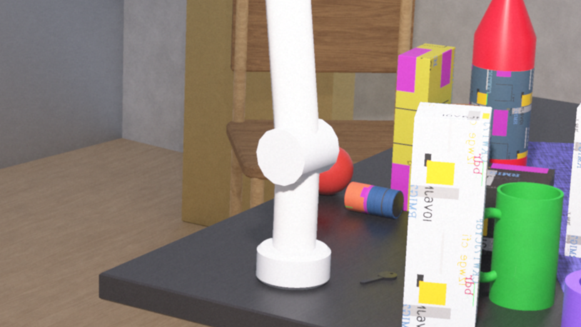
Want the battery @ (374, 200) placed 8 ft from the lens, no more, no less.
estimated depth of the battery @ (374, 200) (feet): 6
